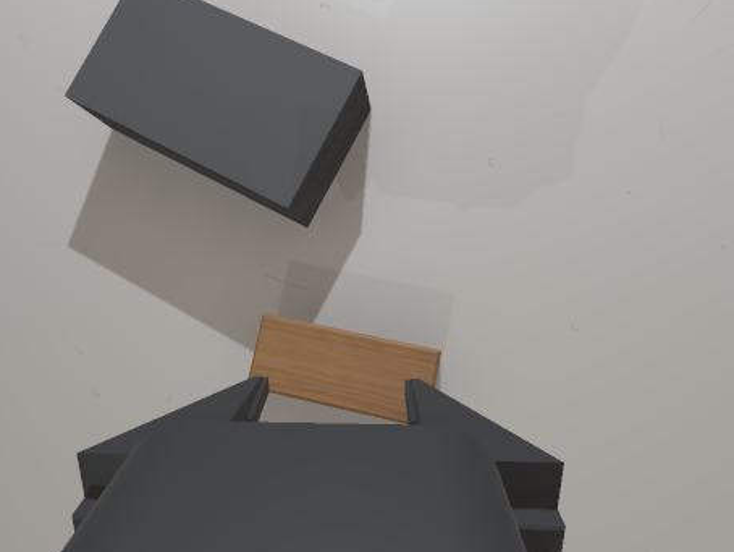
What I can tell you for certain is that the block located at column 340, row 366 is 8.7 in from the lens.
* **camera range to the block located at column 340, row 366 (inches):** 8.7
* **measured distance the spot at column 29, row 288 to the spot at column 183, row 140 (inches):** 4.8
